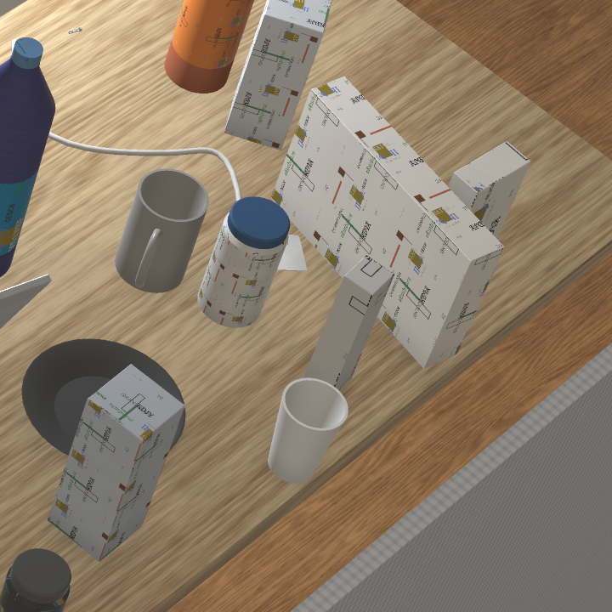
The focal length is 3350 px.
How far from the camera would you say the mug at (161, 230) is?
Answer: 3.57 meters
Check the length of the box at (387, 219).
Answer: 0.29 meters
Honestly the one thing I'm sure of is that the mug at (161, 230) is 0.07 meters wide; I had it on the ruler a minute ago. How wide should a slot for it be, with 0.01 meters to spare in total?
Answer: 0.08 meters
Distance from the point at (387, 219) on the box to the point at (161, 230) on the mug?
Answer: 0.23 meters
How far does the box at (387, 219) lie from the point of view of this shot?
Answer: 3.3 meters
